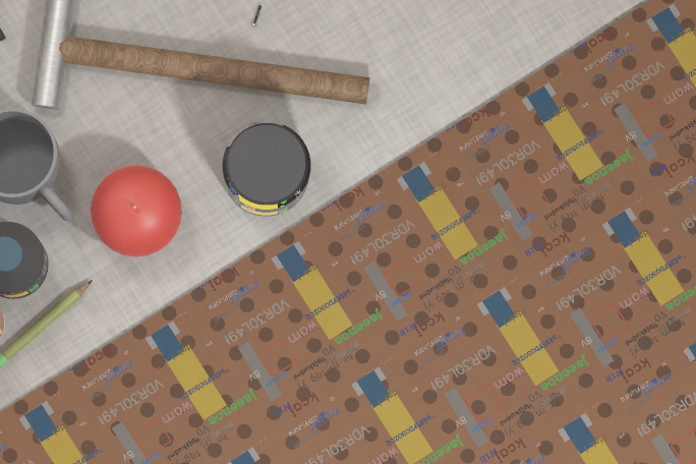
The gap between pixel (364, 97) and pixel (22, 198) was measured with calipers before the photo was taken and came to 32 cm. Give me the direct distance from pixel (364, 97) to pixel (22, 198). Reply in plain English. No need to estimate: it's 32 cm.
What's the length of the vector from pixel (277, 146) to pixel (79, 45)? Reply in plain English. 22 cm
